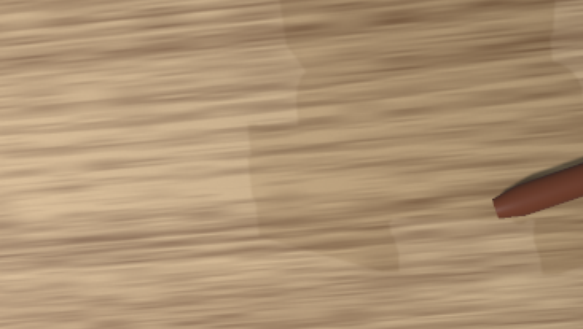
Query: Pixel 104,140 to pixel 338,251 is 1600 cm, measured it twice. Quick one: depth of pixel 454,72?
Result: ~16.3 cm
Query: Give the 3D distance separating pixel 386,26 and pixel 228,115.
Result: ~4.7 cm
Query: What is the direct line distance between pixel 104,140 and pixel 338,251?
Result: That 1600 cm doesn't fit this picture. I'd estimate 6.8 cm.
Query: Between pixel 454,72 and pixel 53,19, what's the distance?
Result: ~10.1 cm
